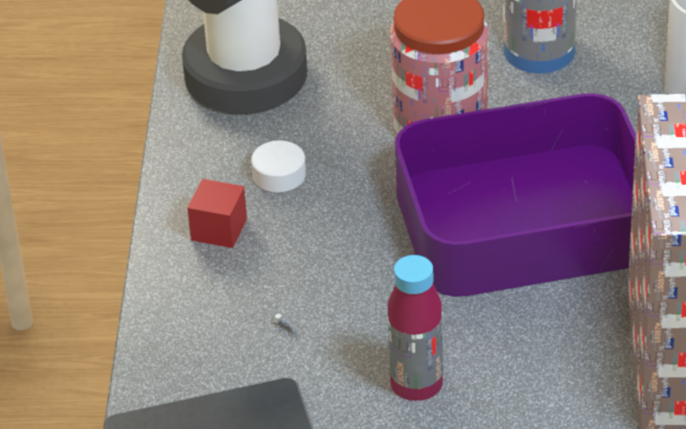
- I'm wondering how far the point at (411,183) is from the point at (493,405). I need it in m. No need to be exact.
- 0.2 meters
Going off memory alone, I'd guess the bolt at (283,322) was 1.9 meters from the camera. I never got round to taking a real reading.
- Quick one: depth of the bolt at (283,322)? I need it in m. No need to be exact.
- 2.1 meters
